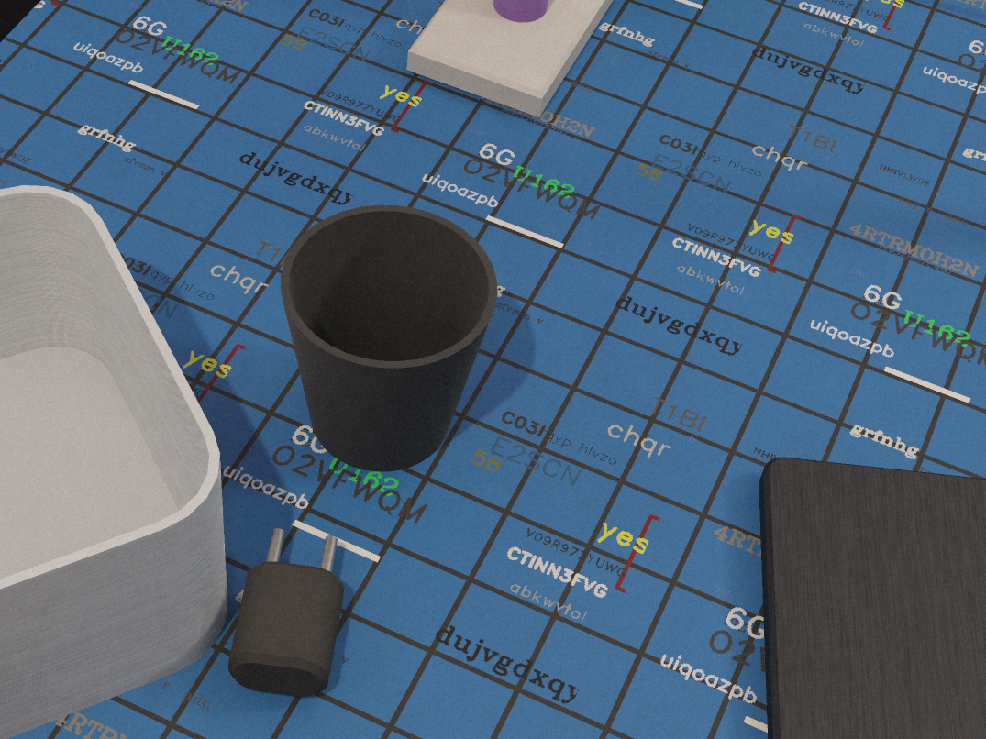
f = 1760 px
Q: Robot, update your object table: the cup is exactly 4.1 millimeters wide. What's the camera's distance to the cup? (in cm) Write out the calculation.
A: 4.1 millimeters can't be right, so I'll go by the picture.
Physical span ≈ 7.0 cm
Opposite edges: (297, 357), (492, 312)
Span in pixels = √((492 − 297)² + (357 − 312)²) = 200 px
Depth = focal length × physical span / span in pixels = 1760 × 7.0 / 200 = 61.6 cm
